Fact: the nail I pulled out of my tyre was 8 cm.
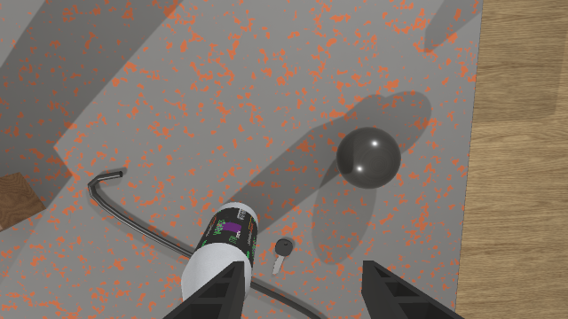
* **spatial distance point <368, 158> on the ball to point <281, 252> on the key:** 14 cm.
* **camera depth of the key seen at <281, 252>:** 30 cm.
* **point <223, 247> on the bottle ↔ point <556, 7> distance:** 130 cm.
